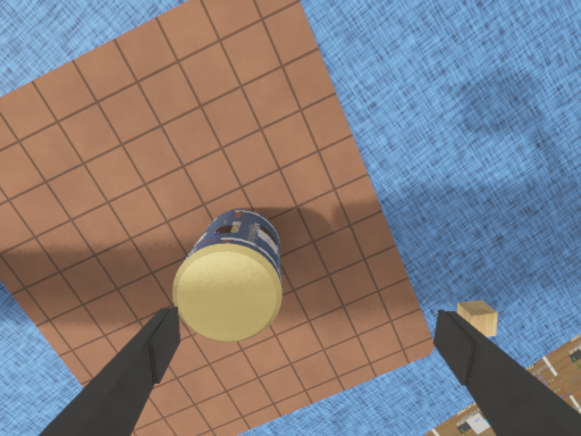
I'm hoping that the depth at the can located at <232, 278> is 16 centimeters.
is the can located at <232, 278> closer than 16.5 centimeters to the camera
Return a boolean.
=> false
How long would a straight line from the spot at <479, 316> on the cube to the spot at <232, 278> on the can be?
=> 26.4 centimeters
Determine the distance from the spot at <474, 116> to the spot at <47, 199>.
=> 40.8 centimeters
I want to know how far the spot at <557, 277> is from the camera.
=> 35.3 centimeters
